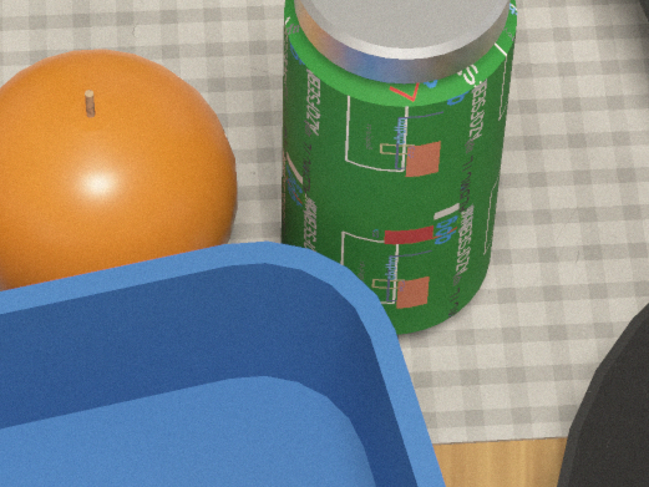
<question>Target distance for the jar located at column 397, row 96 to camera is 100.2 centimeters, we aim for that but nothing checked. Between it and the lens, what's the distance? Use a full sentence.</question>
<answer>Along the camera's viewing axis, the jar located at column 397, row 96 is 83.7 centimeters out.</answer>
